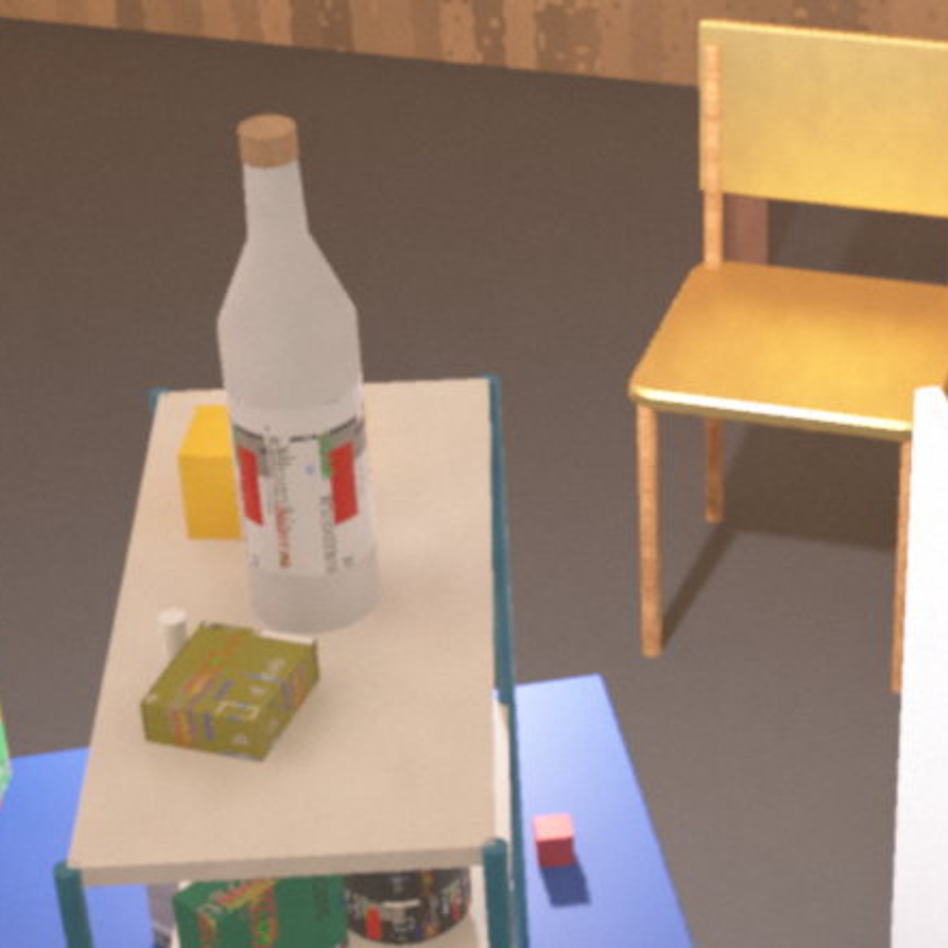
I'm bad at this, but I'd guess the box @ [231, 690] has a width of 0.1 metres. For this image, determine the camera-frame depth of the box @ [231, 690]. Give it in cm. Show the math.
Actual span ~ 7.8 cm
Opposite edges: (160, 678), (302, 703)
Apparent span = sqrt((302 - 160)**2 + (703 - 678)**2) = 144 px
Focal length ~ 2610 px
Distance from the camera = focal length * actual span / apparent span = 2610 * 7.8 / 144 = 141.4 cm
